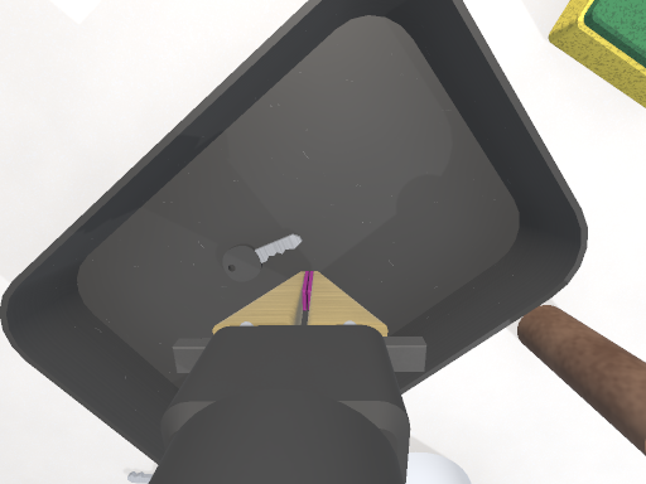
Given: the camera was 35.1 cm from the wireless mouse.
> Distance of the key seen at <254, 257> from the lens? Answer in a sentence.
The camera depth at the key seen at <254, 257> is 16.3 cm.
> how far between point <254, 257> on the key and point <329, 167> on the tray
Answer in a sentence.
Between point <254, 257> on the key and point <329, 167> on the tray, the distance is 6.2 cm.
